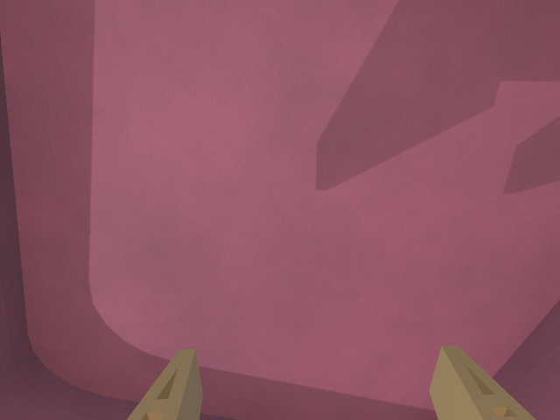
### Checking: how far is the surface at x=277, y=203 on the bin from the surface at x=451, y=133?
about 6.6 centimetres

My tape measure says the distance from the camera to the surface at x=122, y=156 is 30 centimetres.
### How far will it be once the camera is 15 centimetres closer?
15 centimetres

